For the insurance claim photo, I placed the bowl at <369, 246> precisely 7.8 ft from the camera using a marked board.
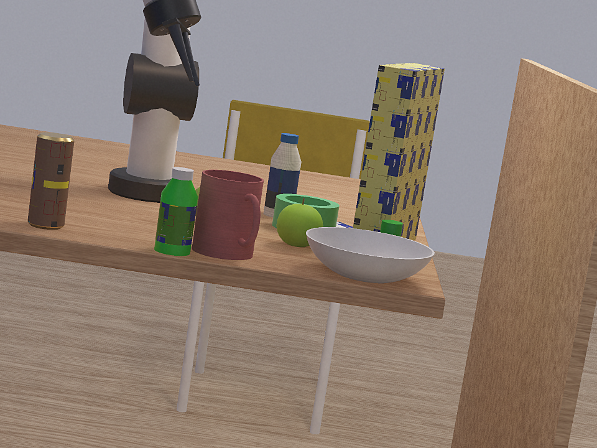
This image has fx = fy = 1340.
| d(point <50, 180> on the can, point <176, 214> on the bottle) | 0.7 ft. |
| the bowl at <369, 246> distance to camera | 7.8 ft. |
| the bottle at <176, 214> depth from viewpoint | 7.2 ft. |
